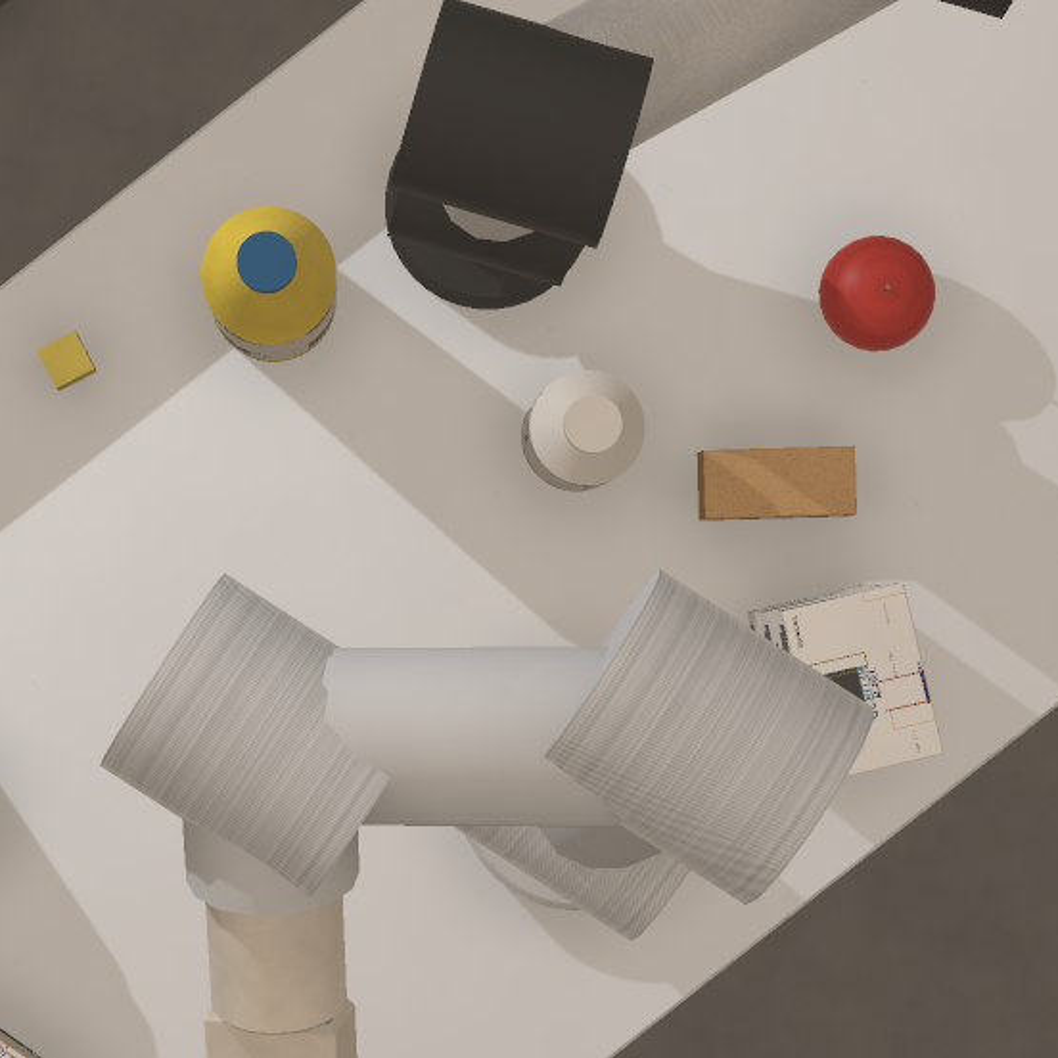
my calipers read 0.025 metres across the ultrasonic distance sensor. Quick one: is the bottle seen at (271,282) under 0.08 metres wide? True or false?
true
